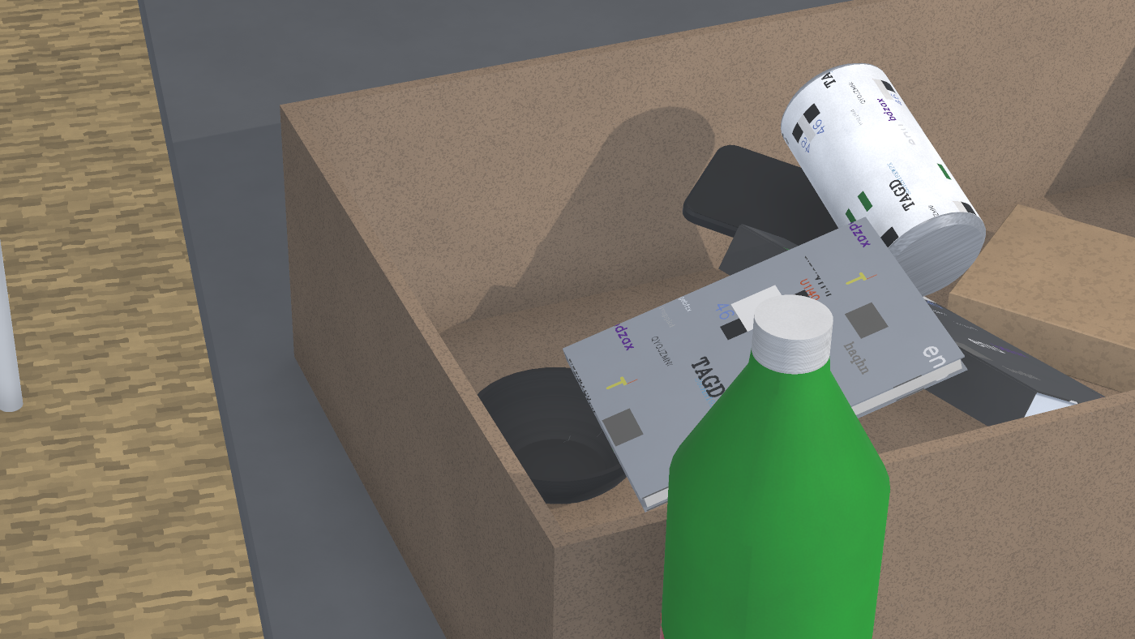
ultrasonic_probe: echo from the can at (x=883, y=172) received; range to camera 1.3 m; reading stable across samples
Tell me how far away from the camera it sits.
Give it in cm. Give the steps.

Depth ~ 130.0 cm (given)
There's nothing to calculate: the depth is 130.0 cm.
